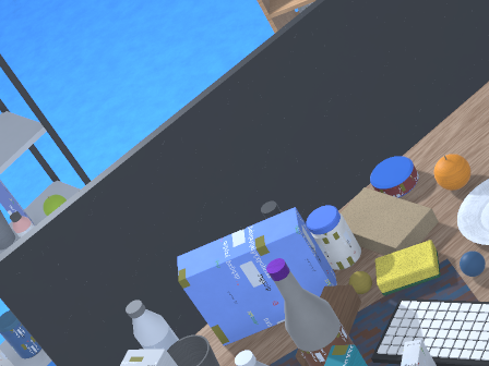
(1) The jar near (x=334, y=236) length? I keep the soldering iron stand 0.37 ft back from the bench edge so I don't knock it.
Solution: Looks like 0.4 ft.
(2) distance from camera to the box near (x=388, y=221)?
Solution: Looks like 8.1 ft.
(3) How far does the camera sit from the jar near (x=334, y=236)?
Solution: 7.9 ft, roughly.
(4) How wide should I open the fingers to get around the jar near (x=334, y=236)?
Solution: I'd say 0.2 ft.
